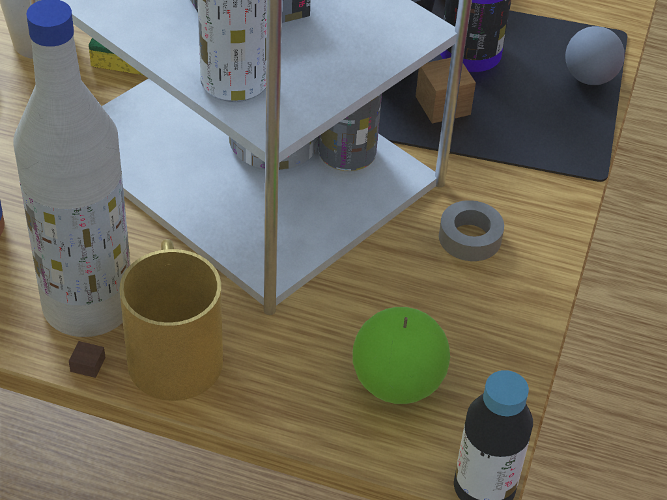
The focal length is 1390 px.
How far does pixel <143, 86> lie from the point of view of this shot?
Approximately 132.4 centimetres.
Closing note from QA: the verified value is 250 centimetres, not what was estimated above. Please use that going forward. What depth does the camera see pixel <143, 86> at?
250 centimetres.
